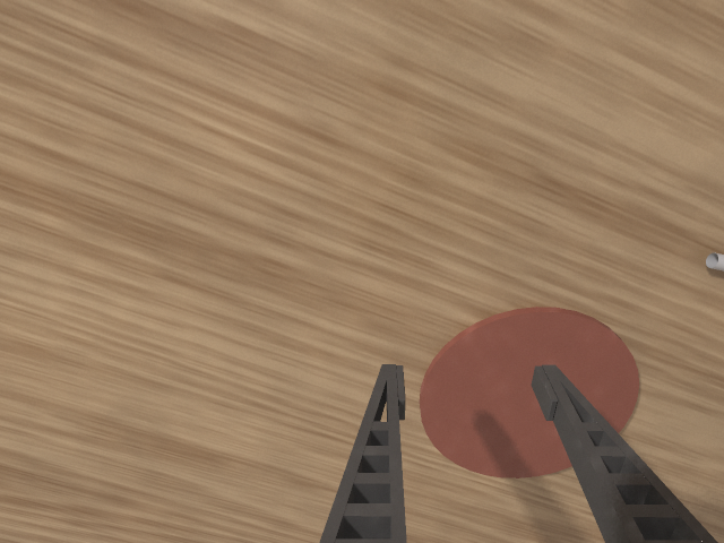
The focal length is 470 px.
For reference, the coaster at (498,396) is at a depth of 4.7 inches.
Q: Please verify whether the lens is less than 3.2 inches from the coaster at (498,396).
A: no
